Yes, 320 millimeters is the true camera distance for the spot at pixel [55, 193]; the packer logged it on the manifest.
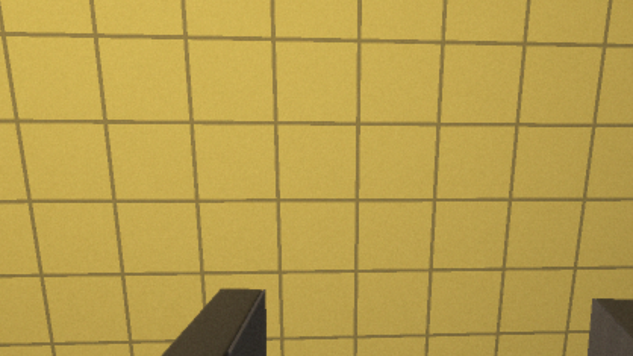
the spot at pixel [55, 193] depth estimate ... 320 millimeters.
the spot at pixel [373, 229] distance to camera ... 321 millimeters.
